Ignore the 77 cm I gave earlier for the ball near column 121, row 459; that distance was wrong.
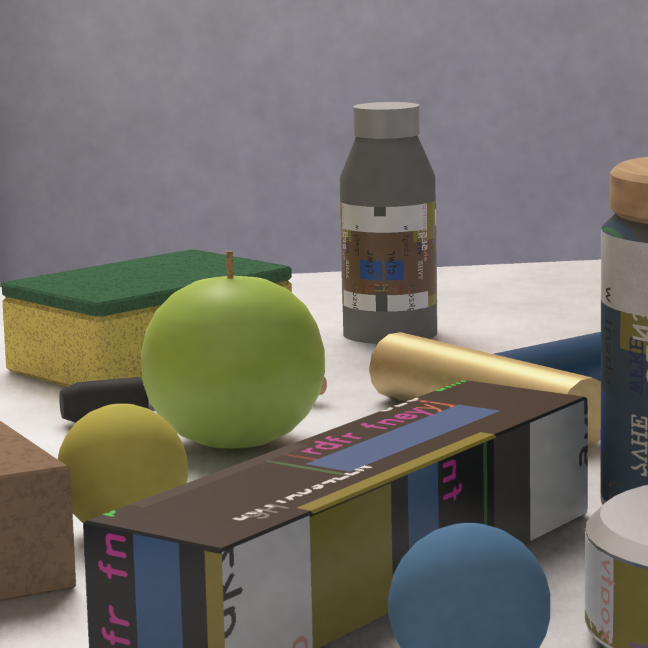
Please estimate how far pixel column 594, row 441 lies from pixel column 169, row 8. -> 142 cm
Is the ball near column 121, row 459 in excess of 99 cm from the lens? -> no
